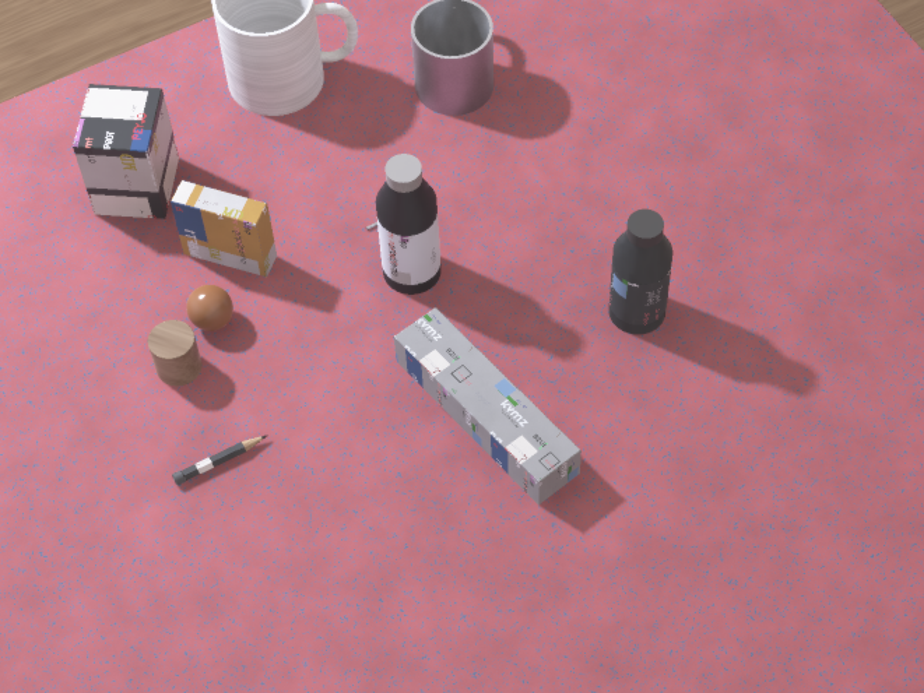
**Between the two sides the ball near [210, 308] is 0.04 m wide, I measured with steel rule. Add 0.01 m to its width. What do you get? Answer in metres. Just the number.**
0.05

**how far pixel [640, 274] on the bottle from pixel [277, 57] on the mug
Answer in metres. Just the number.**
0.41

